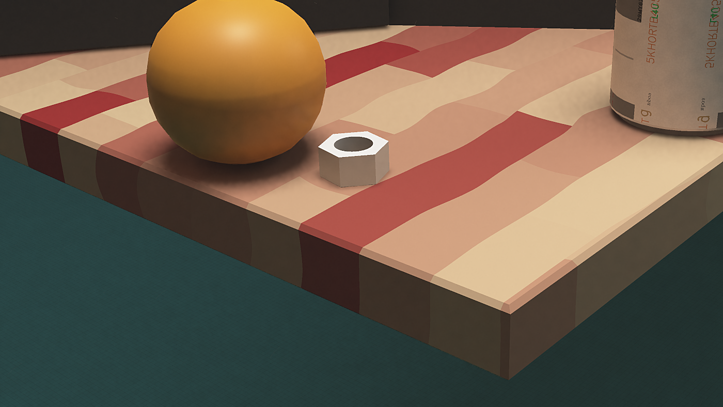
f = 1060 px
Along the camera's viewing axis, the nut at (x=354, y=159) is 0.431 m out.
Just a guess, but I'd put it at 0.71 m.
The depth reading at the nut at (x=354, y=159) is 0.431 m.
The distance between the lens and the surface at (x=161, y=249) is 2.075 m.
